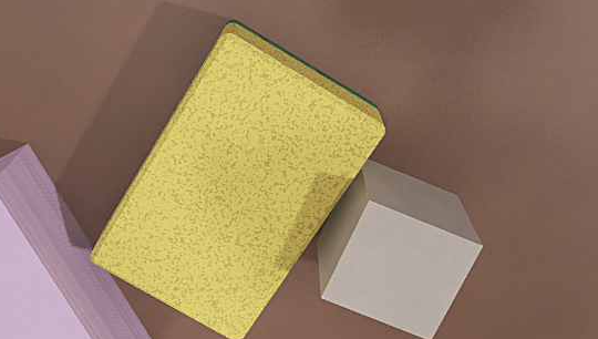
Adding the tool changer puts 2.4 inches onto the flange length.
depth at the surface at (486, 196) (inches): 14
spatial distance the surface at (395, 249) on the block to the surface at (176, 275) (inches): 3
